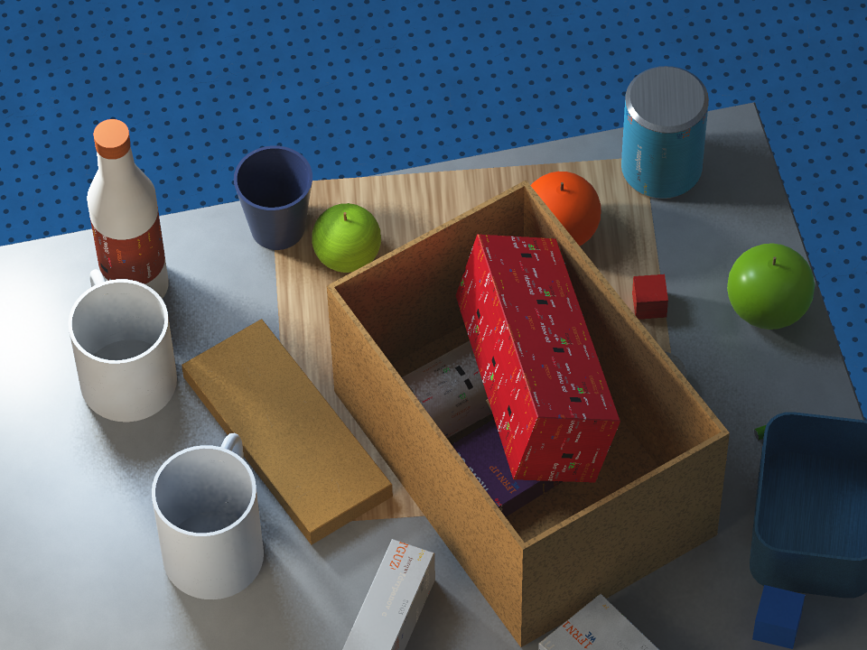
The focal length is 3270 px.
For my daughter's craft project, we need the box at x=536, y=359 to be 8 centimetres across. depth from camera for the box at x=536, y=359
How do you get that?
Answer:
True size: about 10.0 cm
Edge pixels: (480, 375), (591, 340)
Size in the image = sqrt((591 - 480)^2 + (375 - 340)^2) = 116 px
Distance = focal length * true size / size in the image = 3270 * 10.0 / 116 = 281.9 cm
